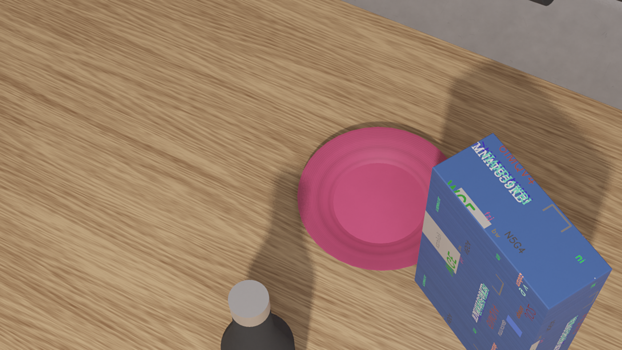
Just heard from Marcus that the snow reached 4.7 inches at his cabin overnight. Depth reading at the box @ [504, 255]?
~29.3 inches.
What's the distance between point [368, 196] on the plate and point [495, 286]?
~9.9 inches.
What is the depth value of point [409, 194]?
~40 inches.
